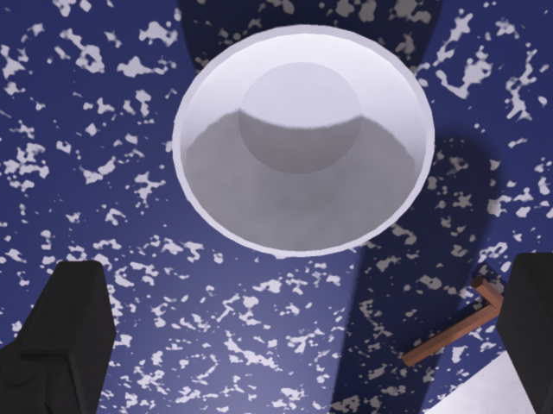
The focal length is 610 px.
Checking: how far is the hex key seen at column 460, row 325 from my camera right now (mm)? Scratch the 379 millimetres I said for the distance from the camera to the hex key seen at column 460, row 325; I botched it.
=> 324 millimetres
